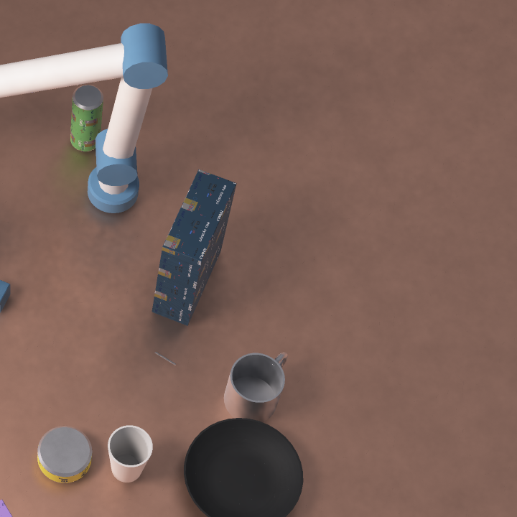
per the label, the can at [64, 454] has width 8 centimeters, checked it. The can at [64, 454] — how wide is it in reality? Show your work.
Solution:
Physical span = 8.0 cm, as given
There's nothing to calculate: the width is 8.0 cm.
